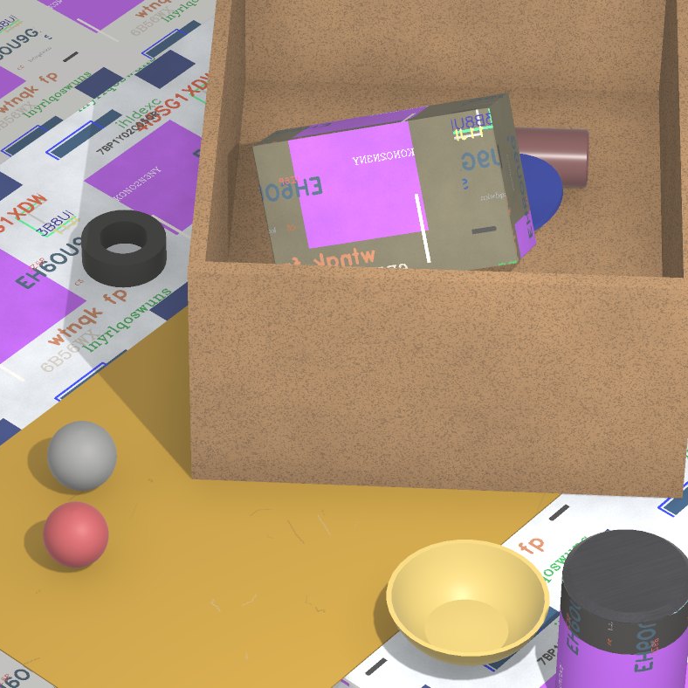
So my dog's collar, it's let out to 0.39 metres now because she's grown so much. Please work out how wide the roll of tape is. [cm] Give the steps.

Depth ≈ 272.9 cm
Endpoints: (81, 248), (166, 248)
Size in pixels = 166 − 81 = 85 px
Focal length ≈ 4210 px
Physical size = depth × size in pixels / focal length = 272.9 × 85 / 4210 = 5.5 cm
